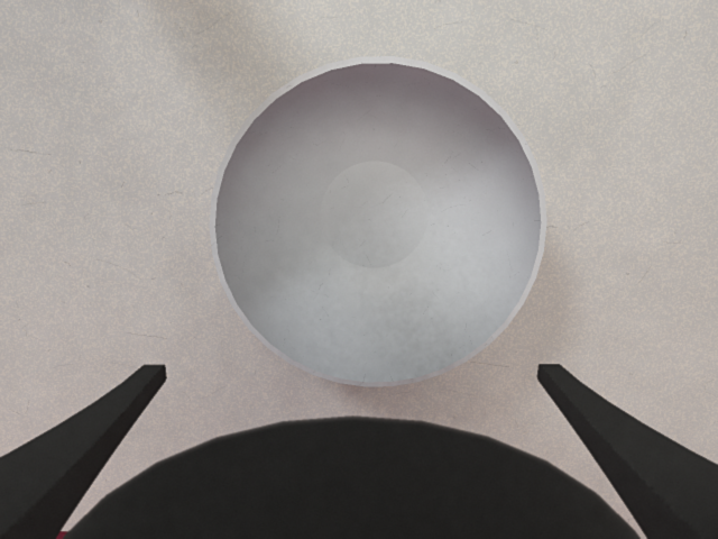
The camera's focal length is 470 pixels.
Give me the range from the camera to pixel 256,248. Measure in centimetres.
28.2 cm

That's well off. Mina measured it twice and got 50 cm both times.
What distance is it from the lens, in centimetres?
50 cm

